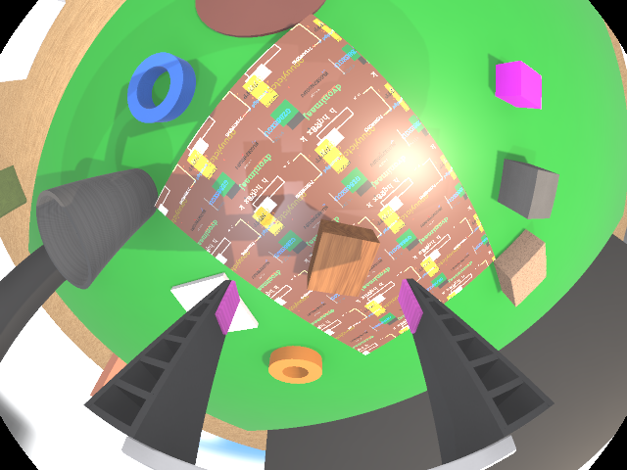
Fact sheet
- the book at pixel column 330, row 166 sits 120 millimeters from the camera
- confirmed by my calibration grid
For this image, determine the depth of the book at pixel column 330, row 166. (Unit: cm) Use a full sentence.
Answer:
In camera coordinates, the book at pixel column 330, row 166 has a depth of 12 centimetres.
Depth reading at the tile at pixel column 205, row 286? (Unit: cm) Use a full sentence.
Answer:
The camera is separated from the tile at pixel column 205, row 286 by 18.6 centimetres.
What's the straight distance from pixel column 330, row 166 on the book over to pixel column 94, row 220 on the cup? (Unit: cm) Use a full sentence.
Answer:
Measured point to point, pixel column 330, row 166 on the book and pixel column 94, row 220 on the cup are 13.7 centimetres apart.
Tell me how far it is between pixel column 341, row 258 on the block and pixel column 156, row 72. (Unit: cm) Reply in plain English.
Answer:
Straight-line distance, pixel column 341, row 258 on the block to pixel column 156, row 72: 18.4 centimetres.
